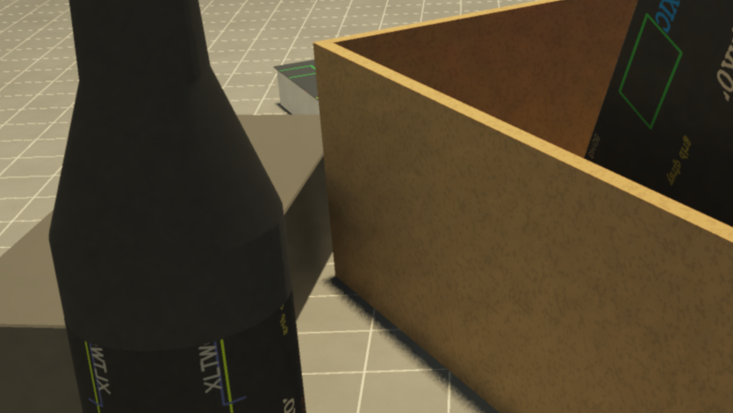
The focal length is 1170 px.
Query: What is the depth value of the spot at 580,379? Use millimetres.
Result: 399mm.
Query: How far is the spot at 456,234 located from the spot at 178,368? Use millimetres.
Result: 187mm.
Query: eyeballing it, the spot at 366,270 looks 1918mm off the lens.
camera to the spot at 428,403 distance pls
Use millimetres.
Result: 472mm.
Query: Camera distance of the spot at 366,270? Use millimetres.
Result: 550mm.
